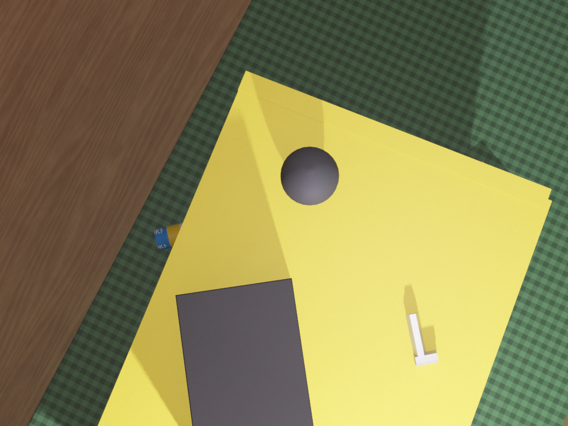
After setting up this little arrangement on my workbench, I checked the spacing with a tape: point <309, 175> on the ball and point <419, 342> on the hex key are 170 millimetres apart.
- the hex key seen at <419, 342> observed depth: 765 millimetres
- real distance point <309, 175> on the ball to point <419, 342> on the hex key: 170 millimetres
